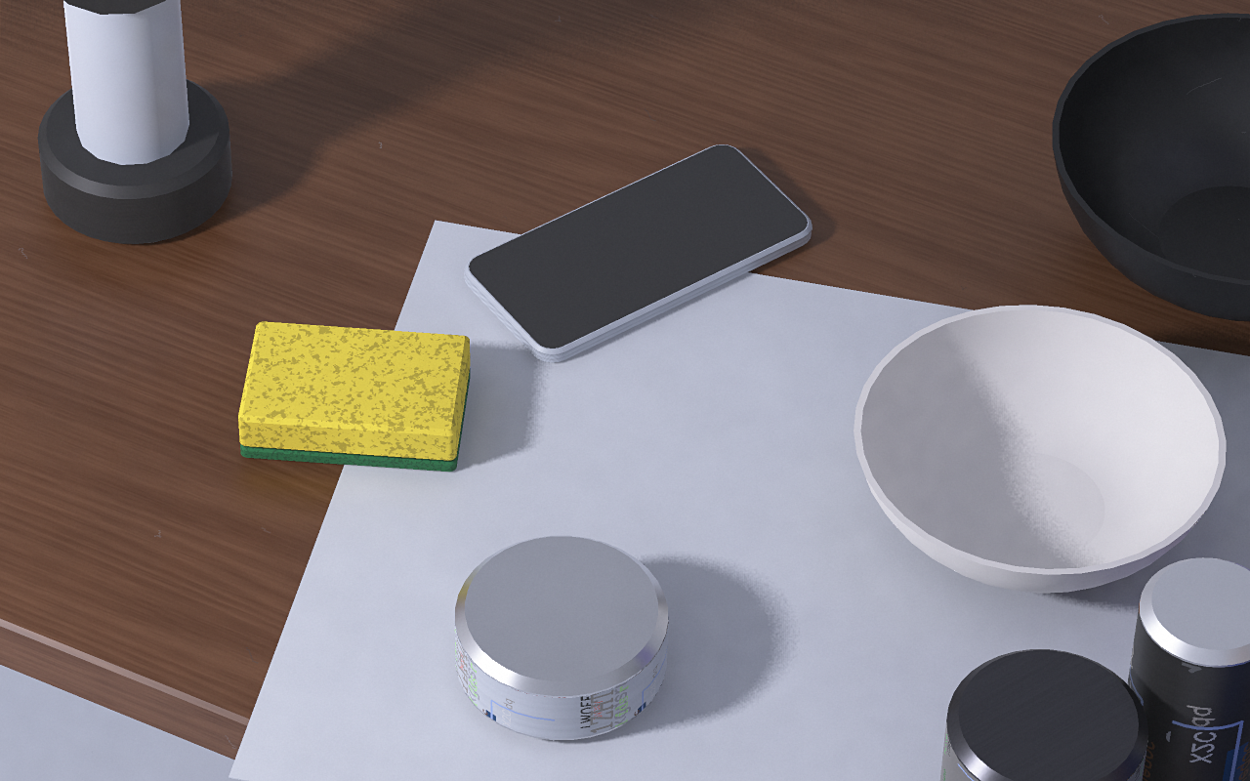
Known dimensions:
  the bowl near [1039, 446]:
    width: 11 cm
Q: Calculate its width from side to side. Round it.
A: 11 cm
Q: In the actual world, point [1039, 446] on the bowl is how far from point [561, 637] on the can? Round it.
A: approximately 18 cm
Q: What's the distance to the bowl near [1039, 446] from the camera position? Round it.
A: approximately 135 cm
